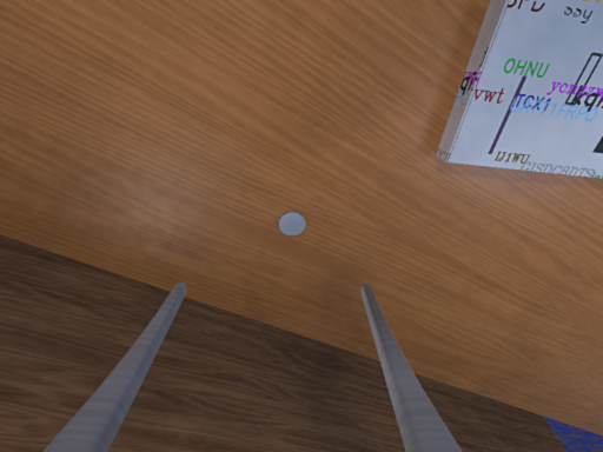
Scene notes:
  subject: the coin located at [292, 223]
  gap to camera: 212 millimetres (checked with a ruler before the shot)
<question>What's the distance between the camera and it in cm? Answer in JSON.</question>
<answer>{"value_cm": 21.2}</answer>
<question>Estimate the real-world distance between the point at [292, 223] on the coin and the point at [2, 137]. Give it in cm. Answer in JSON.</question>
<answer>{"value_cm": 19.6}</answer>
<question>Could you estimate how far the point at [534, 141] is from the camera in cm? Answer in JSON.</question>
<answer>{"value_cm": 17.5}</answer>
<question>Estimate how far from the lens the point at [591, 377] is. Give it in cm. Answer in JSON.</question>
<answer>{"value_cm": 34.2}</answer>
